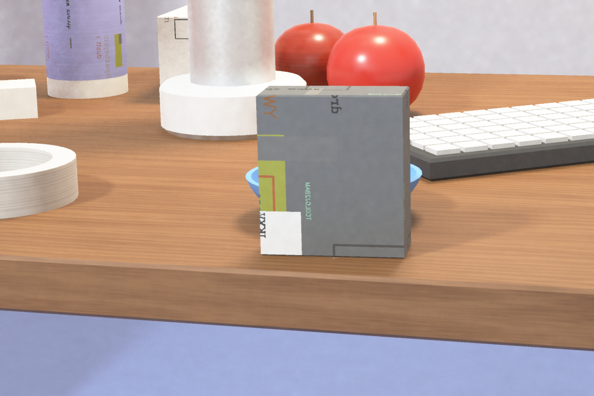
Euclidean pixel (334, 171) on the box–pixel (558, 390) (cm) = 249.3
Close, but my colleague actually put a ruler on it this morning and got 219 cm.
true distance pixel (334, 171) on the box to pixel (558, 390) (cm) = 219
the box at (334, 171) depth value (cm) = 67.3
